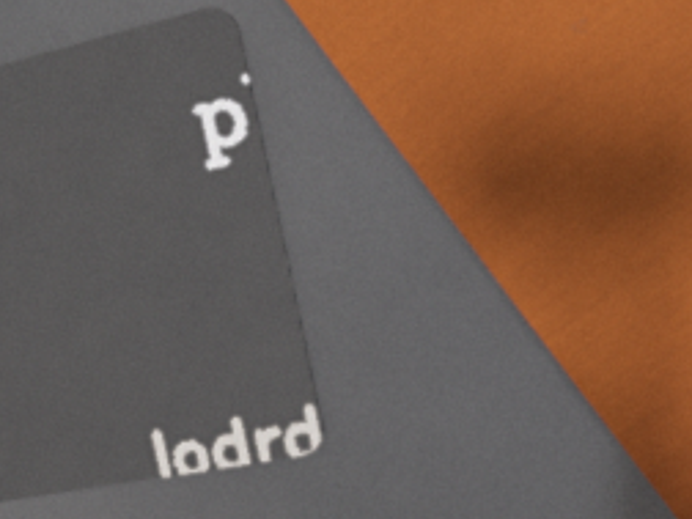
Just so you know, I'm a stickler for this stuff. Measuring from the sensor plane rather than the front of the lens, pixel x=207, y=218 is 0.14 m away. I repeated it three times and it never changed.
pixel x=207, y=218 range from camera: 0.14 m
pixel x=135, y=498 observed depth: 0.146 m
